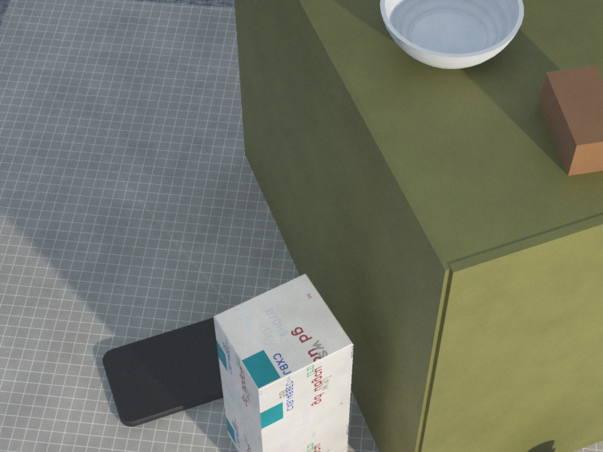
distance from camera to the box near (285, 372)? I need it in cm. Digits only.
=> 80.5
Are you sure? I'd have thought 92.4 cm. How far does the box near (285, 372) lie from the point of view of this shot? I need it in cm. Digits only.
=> 80.5
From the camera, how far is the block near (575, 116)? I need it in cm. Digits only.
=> 69.8
